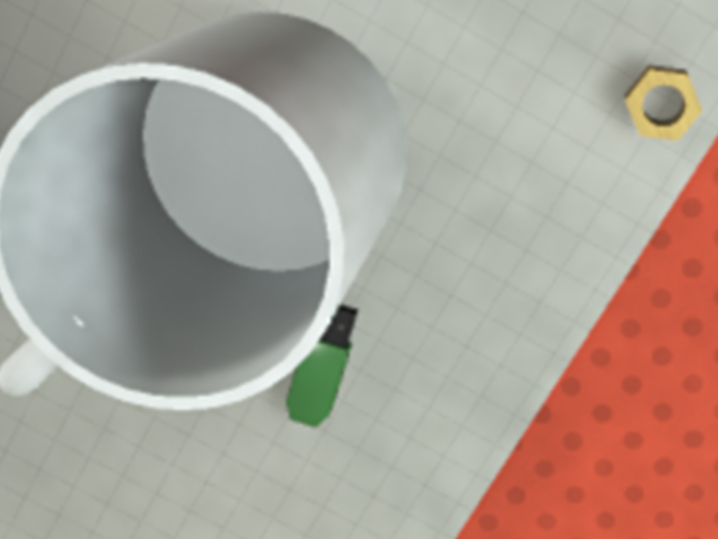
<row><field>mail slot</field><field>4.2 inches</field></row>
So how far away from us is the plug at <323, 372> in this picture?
14.7 inches
